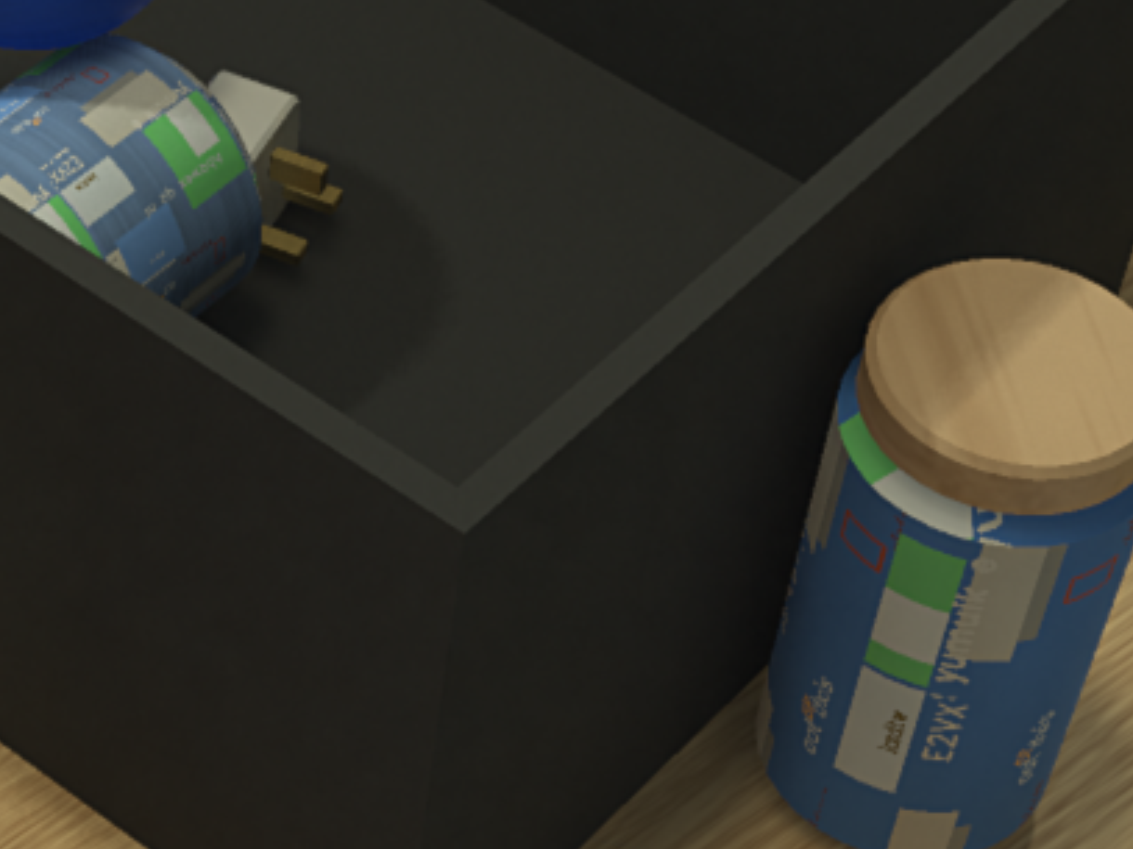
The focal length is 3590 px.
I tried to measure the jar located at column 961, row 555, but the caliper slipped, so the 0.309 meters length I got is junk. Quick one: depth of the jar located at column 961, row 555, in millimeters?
about 762mm

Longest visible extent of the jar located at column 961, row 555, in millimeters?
about 144mm

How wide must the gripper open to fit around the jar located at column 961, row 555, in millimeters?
about 68mm

